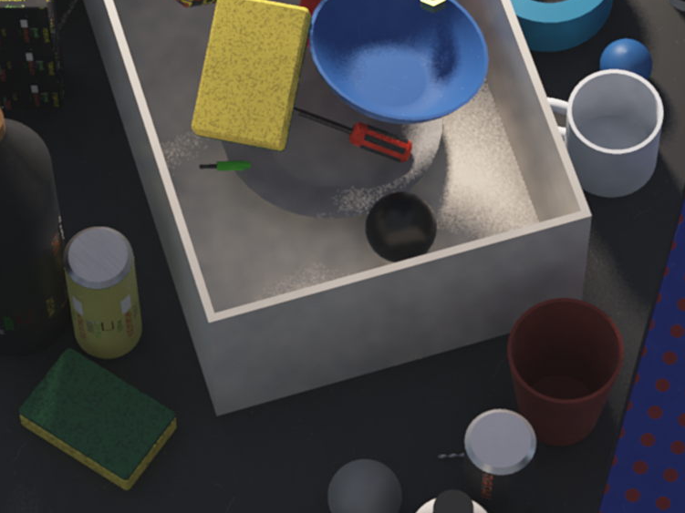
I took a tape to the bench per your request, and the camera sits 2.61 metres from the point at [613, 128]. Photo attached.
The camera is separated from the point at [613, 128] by 2.61 metres.
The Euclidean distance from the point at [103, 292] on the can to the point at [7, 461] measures 0.14 metres.
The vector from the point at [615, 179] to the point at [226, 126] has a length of 0.28 metres.
